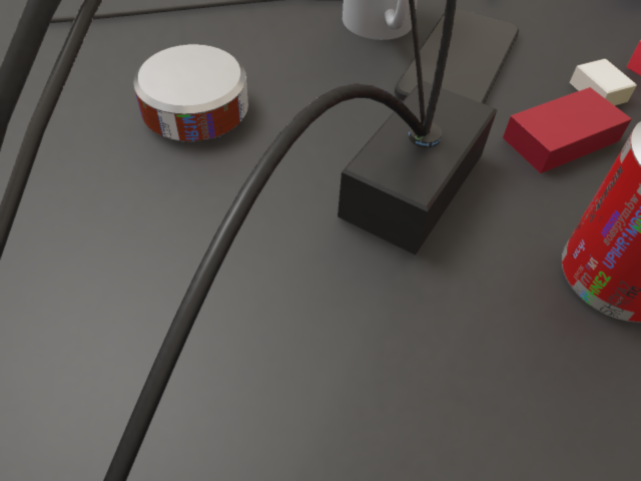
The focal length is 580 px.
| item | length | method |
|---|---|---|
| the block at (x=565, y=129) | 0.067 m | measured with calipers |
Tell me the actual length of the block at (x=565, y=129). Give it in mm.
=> The longest visible dimension of the block at (x=565, y=129) is 67 mm.
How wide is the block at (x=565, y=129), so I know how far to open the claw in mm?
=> The physical width of the block at (x=565, y=129) comes out to 38 mm.
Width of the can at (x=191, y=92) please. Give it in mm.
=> The width of the can at (x=191, y=92) is 62 mm.
